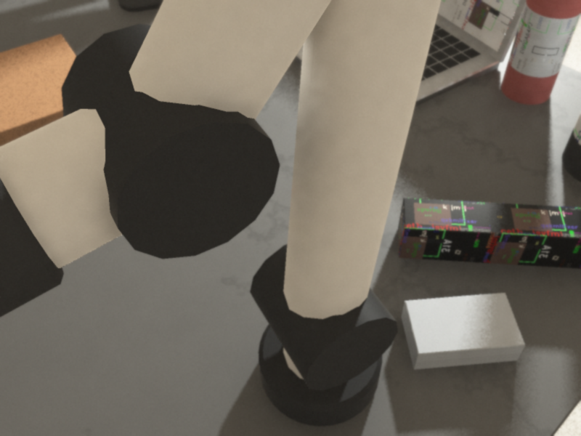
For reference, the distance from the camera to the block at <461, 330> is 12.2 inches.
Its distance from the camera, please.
12.2 inches.
